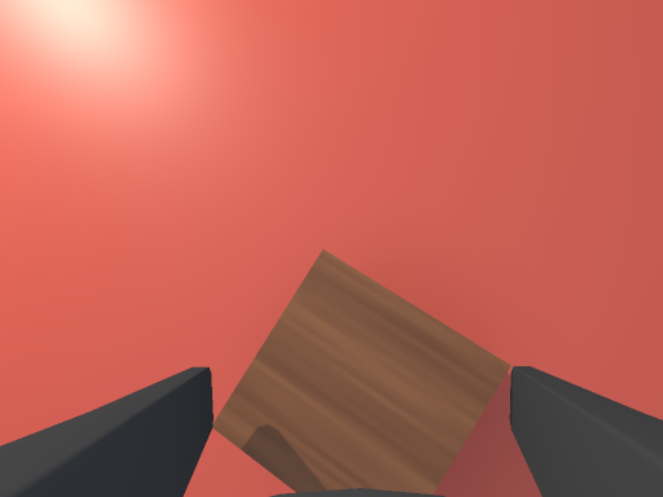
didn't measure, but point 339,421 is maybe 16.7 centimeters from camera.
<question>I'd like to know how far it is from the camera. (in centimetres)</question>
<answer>~14.6 cm</answer>
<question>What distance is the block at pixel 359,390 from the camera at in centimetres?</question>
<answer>~14.7 cm</answer>
